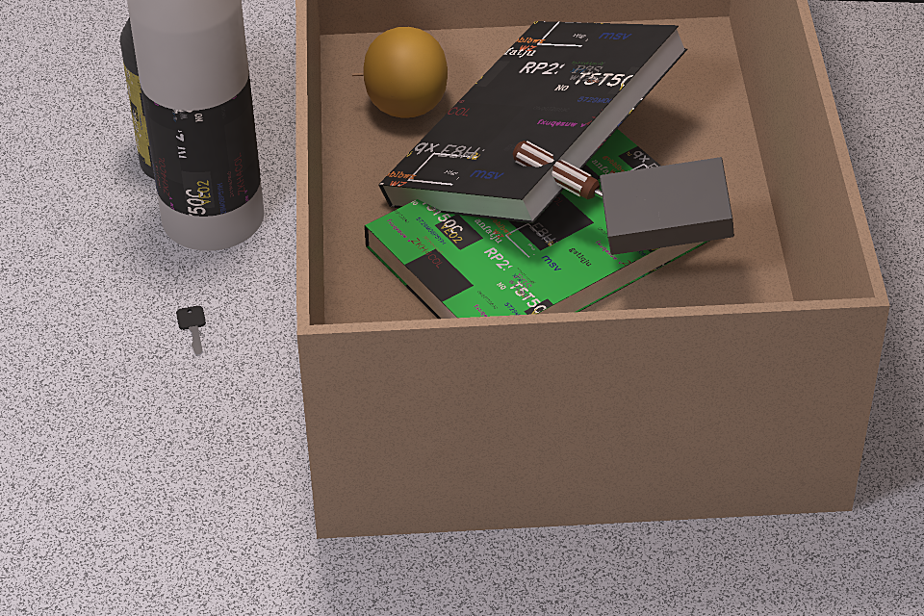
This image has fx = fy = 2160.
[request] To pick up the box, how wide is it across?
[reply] 0.07 meters
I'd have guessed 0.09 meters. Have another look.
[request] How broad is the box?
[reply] 0.07 meters
